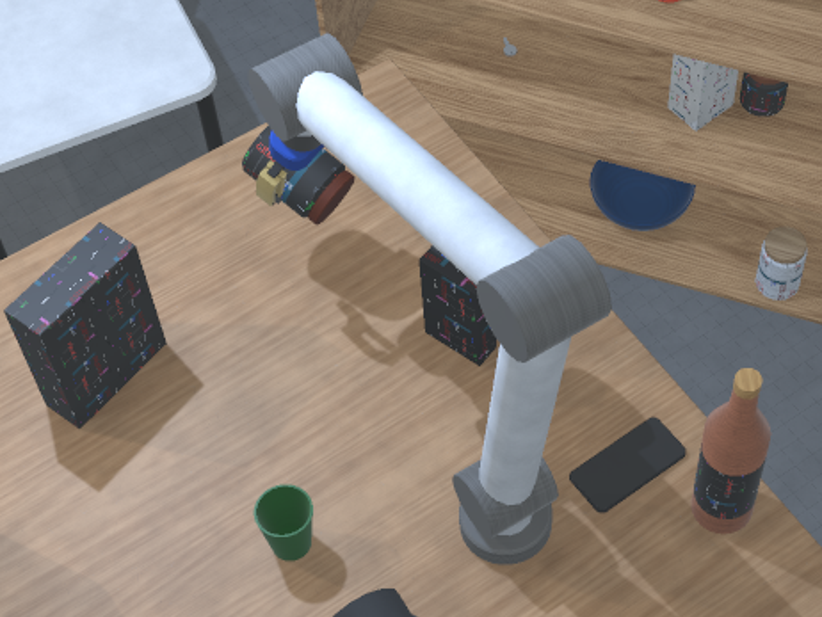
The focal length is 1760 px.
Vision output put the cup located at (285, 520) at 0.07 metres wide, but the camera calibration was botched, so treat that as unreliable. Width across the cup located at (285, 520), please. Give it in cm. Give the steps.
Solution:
Distance from the camera ≈ 208.9 cm
Edge pixels: (257, 522), (312, 522)
Size in the image = 312 - 257 = 55 px
Physical size = distance from the camera × size in the image / focal length = 208.9 × 55 / 1760 = 6.5 cm
